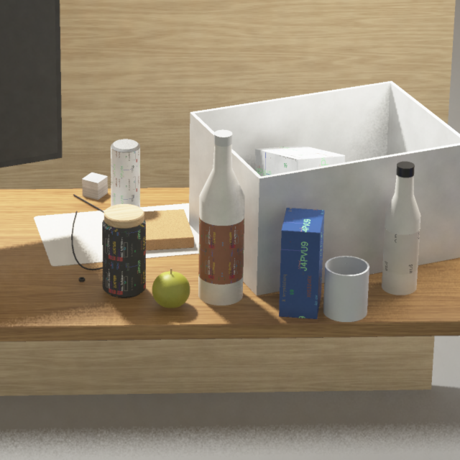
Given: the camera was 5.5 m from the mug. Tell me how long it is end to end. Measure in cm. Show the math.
Depth = 550.0 cm (your figure)
Endpoints: (344, 321), (347, 256)
Apparent span = sqrt((347 - 344)^2 + (321 - 256)^2) = 65 px
Focal length ≈ 2360 px
Real span = depth * apparent span / focal length = 550.0 * 65 / 2360 = 15.1 cm
